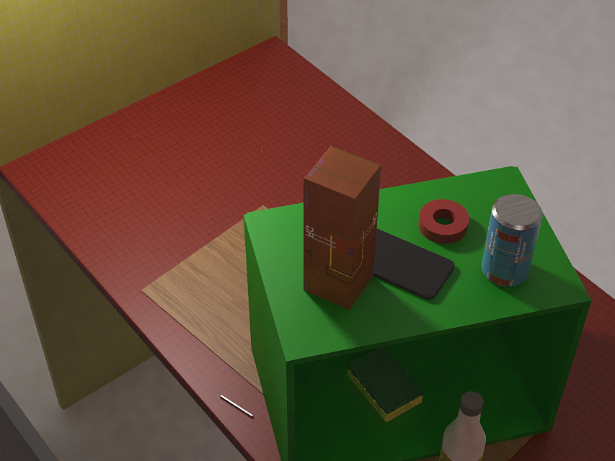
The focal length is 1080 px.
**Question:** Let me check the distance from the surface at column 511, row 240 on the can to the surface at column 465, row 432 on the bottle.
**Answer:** The distance is about 0.29 m.

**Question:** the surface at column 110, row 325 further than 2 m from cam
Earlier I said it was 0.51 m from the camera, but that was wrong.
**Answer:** yes

